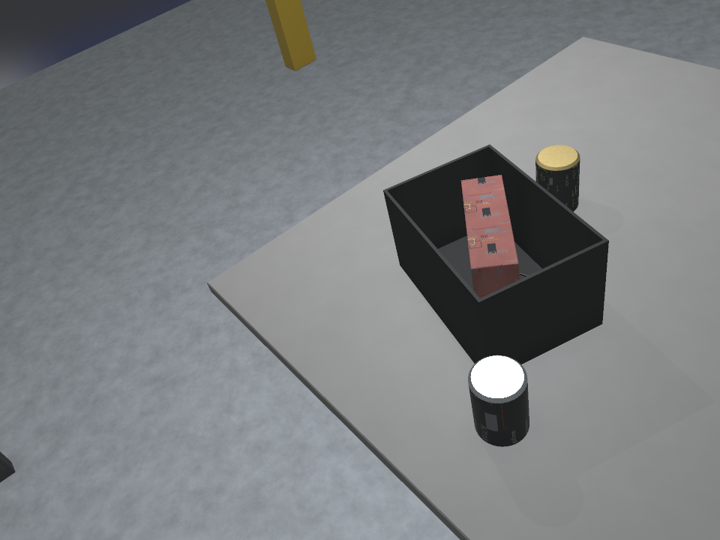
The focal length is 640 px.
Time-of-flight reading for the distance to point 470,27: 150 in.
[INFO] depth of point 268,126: 135.6 in
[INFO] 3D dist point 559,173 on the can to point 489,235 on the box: 10.5 in
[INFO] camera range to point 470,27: 150 in
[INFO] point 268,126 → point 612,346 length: 109 in
